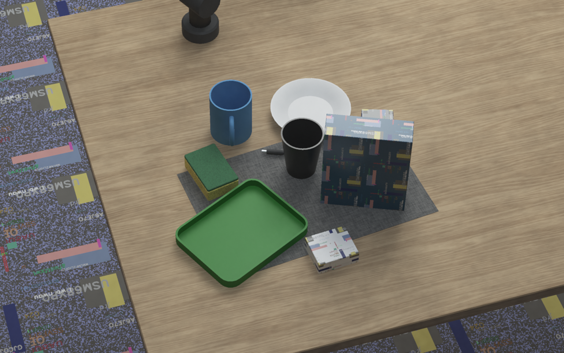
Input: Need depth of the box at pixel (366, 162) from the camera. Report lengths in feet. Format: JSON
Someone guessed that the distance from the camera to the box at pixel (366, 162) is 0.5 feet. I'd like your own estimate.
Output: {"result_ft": 9.4}
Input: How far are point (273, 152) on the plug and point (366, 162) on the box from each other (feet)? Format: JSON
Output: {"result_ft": 0.9}
